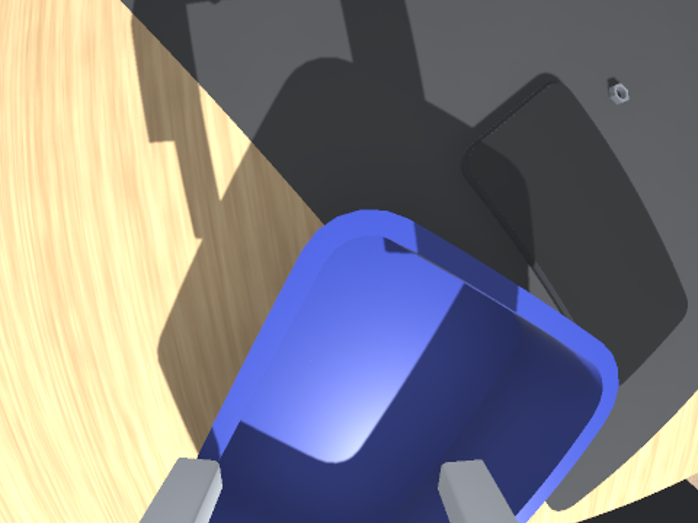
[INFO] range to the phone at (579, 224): 174 mm.
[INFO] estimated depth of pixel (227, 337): 187 mm.
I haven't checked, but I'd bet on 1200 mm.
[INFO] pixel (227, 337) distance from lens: 187 mm.
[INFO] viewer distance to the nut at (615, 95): 170 mm.
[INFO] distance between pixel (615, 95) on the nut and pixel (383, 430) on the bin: 210 mm.
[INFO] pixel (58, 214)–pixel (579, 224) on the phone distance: 264 mm.
